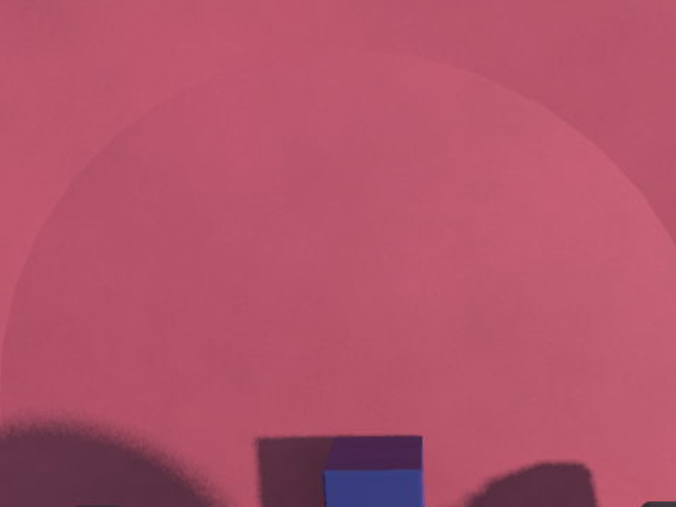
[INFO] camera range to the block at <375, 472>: 14.6 cm
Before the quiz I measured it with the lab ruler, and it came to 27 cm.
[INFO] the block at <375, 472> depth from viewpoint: 27 cm
